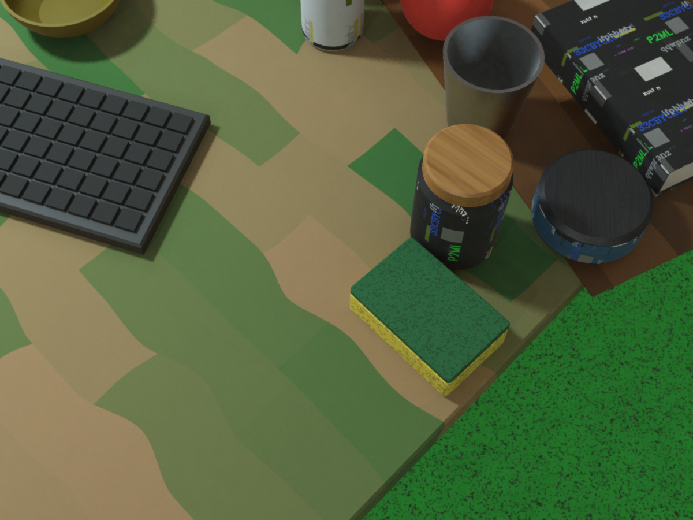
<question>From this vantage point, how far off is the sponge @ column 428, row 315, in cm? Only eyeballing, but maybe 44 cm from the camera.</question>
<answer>roughly 63.1 cm</answer>
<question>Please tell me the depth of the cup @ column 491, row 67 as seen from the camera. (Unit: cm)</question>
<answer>roughly 73.3 cm</answer>
